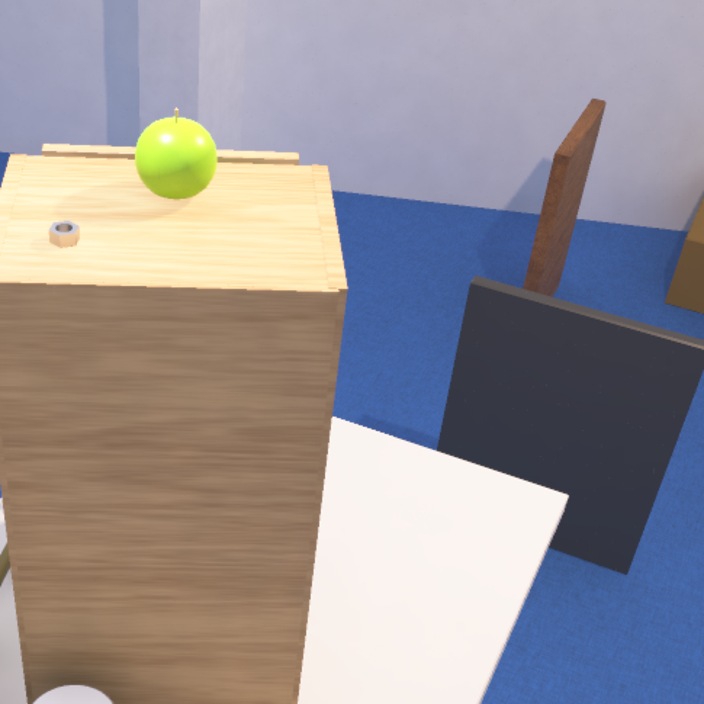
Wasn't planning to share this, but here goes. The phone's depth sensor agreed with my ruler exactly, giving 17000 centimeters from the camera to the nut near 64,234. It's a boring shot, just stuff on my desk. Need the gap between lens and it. That 17000 centimeters doesn't fit this picture. I'd estimate 82 centimeters.
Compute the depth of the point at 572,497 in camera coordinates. 255.1 centimeters
